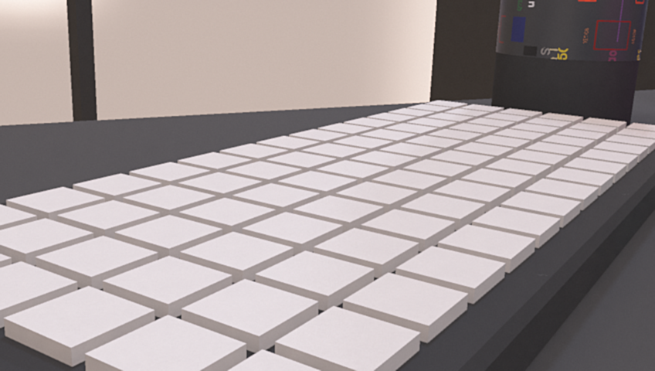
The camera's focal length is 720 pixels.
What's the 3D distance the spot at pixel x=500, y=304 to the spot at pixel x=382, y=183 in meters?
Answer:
0.077 metres.
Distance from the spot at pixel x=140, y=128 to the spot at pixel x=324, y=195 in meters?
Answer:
0.193 metres.
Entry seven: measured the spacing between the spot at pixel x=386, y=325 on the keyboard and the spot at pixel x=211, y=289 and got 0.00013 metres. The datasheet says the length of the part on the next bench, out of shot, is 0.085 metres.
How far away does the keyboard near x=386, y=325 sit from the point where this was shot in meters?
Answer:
0.113 metres.
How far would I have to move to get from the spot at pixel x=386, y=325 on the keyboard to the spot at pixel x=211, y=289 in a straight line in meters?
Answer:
Roughly 0.033 metres. The 0.00013 metres figure must have the wrong number or unit.
